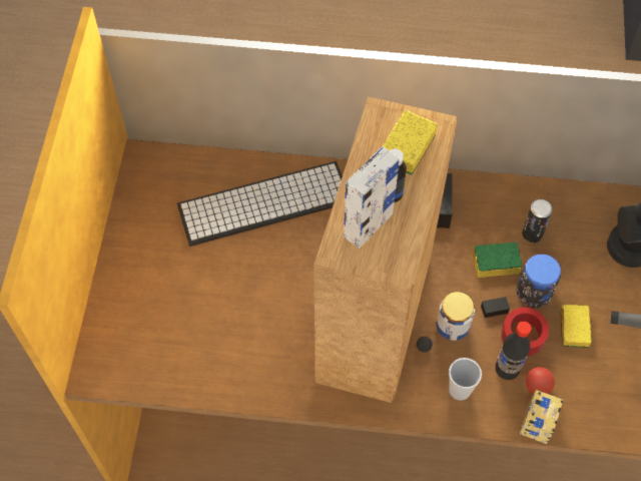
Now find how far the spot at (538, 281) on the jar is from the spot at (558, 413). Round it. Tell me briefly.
0.3 m or so.

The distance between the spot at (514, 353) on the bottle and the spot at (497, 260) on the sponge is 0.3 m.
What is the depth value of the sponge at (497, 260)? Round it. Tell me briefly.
2.5 m from the camera.

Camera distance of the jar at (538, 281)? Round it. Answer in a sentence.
That's 2.3 m.

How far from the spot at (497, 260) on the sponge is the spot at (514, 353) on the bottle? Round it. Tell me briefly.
Straight line: 0.3 m.

